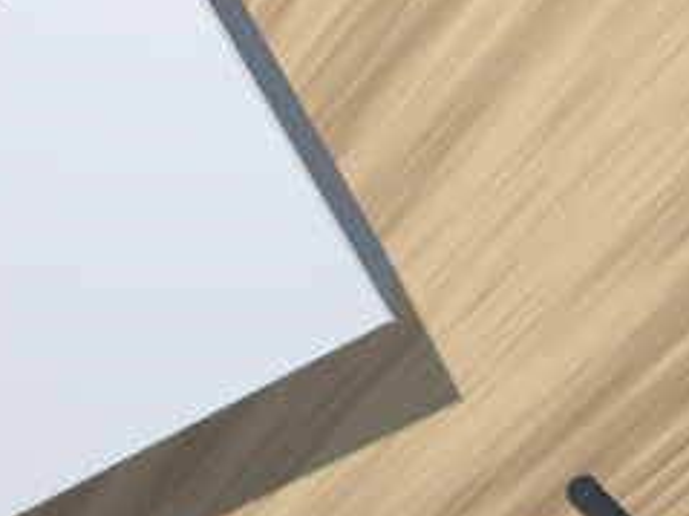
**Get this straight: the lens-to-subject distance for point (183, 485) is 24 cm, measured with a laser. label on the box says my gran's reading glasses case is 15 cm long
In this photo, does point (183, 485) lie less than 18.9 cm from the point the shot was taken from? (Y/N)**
N.

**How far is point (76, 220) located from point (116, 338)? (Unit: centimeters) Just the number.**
2.8

